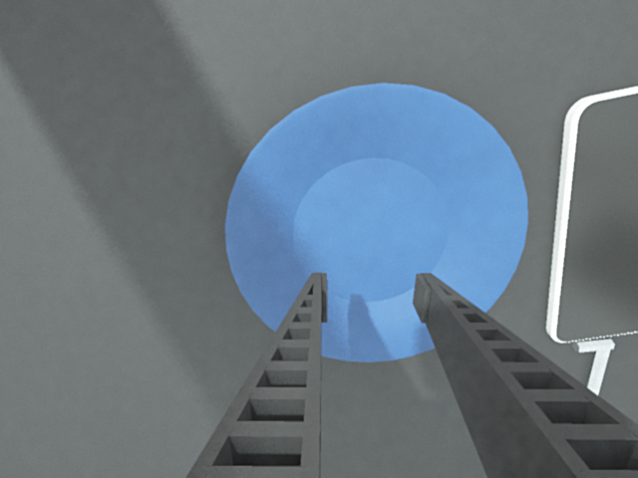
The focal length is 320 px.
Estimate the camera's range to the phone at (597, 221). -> 0.187 m
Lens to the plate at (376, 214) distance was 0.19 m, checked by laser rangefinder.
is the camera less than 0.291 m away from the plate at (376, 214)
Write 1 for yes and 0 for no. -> 1
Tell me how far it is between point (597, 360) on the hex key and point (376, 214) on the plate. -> 0.2 m
